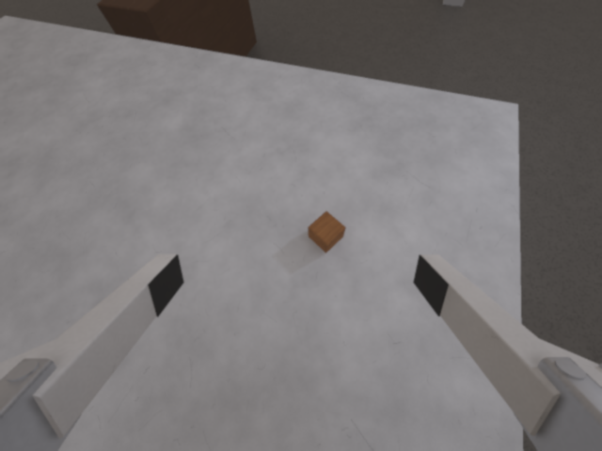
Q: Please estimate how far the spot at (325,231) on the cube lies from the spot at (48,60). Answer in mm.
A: 684
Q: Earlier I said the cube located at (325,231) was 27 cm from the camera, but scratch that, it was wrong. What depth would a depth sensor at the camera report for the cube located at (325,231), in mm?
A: 261
